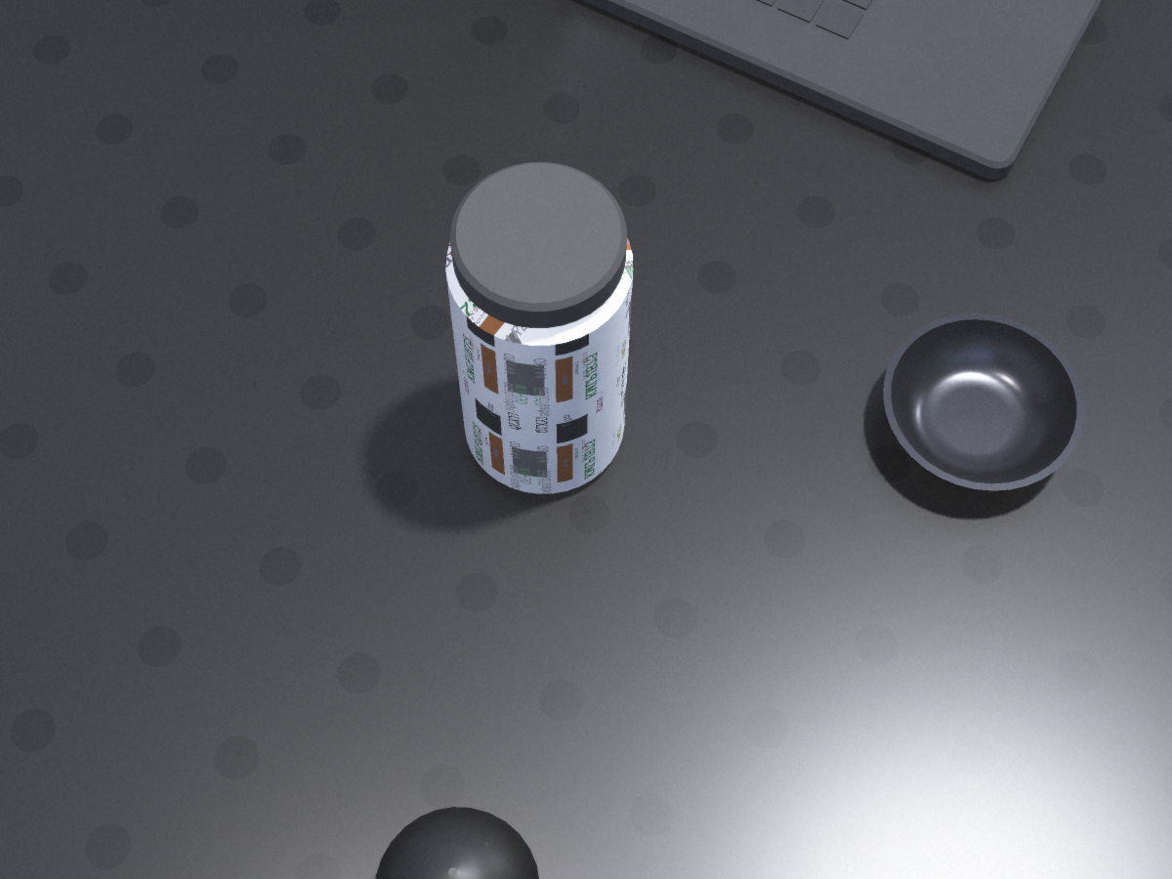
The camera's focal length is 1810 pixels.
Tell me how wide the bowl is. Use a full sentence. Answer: Width-wise, the bowl comes in at 3.1 inches.
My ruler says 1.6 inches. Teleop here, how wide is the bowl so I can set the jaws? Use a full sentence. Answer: Width-wise, the bowl comes in at 1.6 inches.
